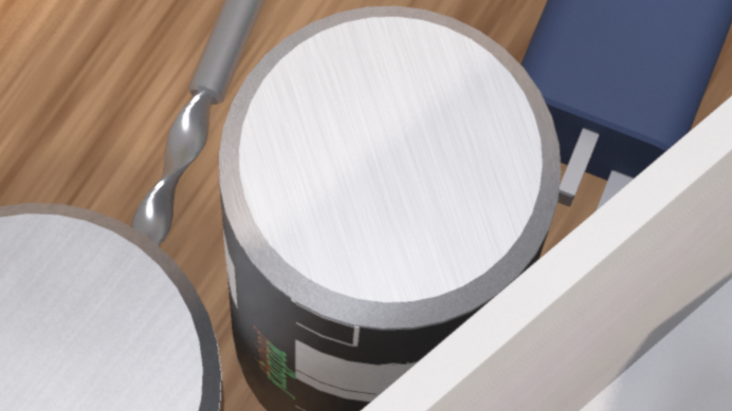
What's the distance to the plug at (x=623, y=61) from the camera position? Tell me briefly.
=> That's 21.9 inches.
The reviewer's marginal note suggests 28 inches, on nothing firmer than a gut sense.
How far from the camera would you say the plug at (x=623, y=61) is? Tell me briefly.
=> About 21.9 inches from the camera.
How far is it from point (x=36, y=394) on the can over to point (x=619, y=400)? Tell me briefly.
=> roughly 5.4 inches
